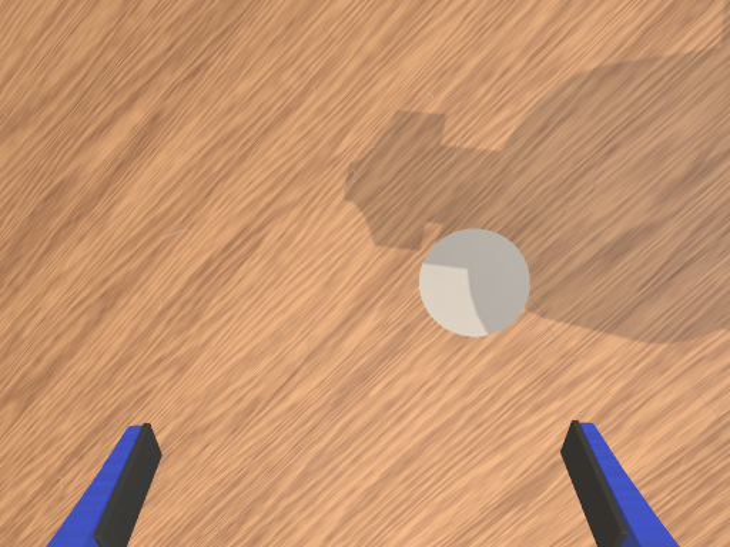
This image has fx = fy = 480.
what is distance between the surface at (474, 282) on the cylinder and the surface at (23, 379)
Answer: Around 0.287 m, point to point.
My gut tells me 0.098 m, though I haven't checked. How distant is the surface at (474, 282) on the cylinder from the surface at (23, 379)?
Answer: Around 0.287 m.
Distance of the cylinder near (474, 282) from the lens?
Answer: The camera is 0.217 m from the cylinder near (474, 282).
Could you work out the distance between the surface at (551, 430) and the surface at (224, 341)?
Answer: About 0.183 m apart.
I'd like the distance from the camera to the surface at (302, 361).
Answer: Roughly 0.27 m.
